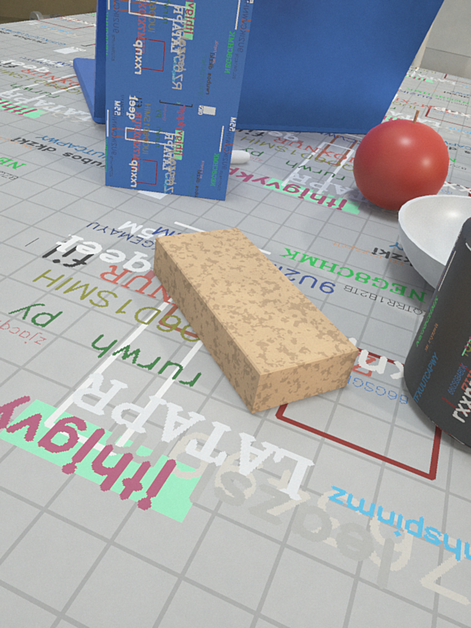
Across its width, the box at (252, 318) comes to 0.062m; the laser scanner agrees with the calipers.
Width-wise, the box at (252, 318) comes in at 0.062m.
